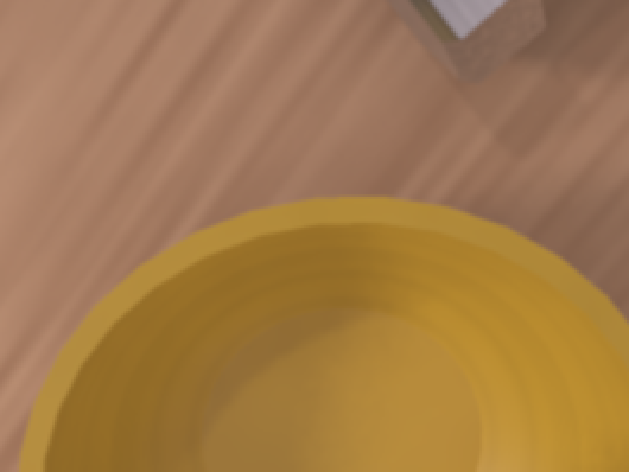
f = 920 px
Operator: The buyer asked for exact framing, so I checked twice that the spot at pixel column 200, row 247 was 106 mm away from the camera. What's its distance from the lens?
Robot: 106 mm
